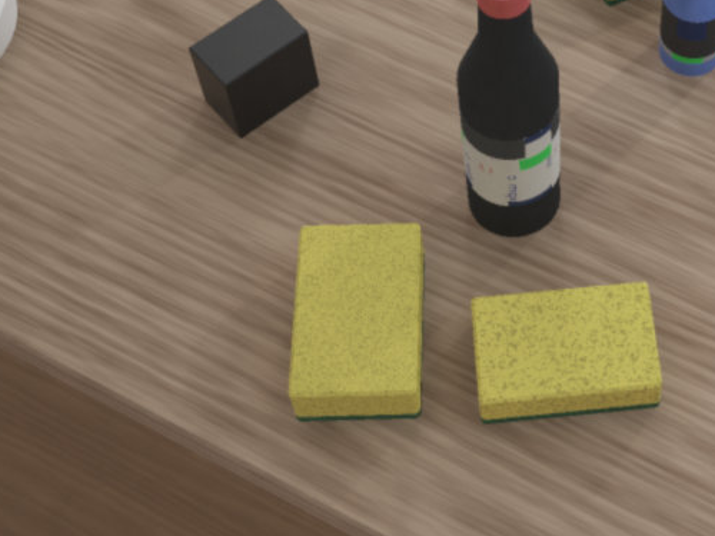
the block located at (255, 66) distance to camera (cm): 108
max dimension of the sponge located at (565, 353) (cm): 11
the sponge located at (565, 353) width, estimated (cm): 8
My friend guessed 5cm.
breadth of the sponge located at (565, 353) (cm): 8
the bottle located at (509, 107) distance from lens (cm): 96
